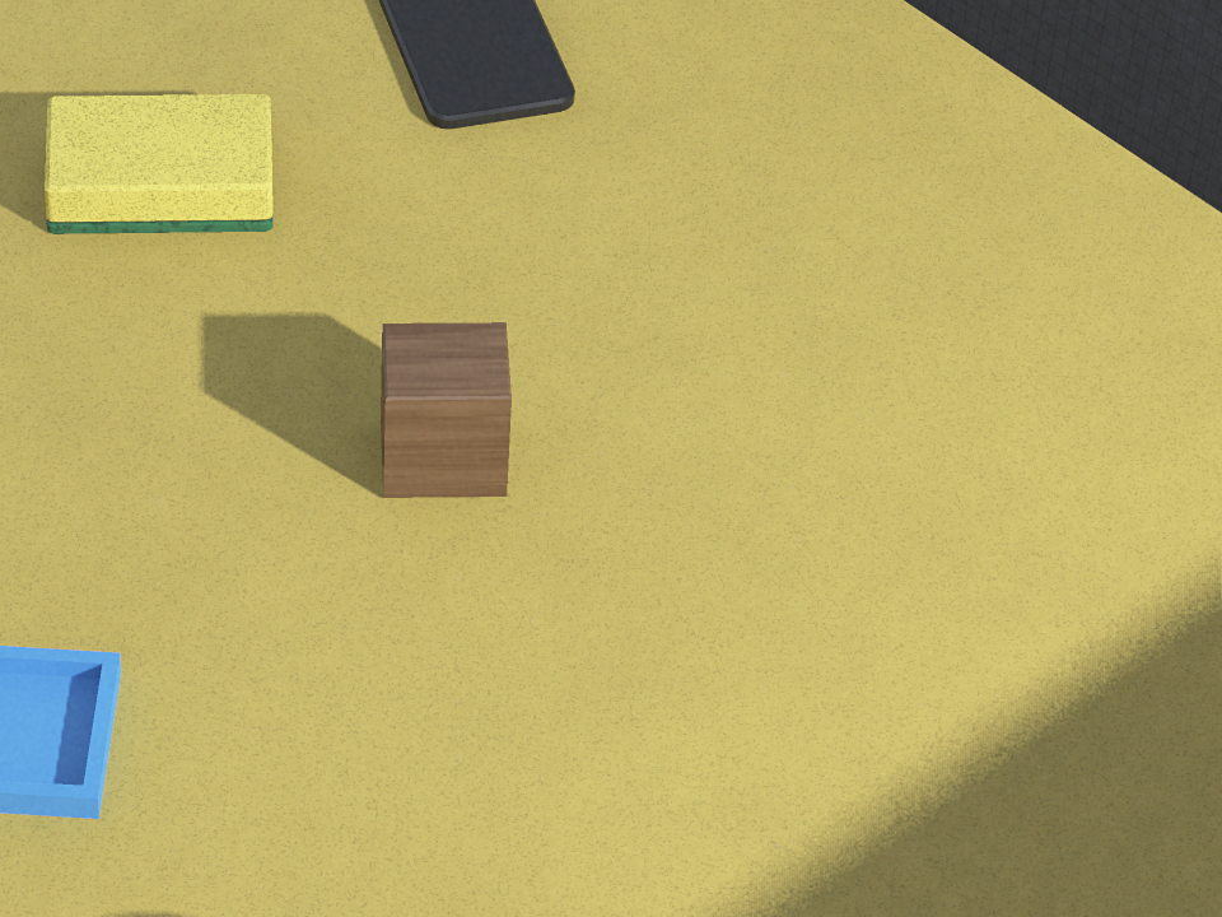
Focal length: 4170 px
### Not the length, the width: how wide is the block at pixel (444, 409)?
about 0.05 m

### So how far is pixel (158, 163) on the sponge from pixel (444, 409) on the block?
about 0.22 m

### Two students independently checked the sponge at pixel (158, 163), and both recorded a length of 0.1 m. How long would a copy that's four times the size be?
0.4 m

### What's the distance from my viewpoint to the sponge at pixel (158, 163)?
about 1.85 m

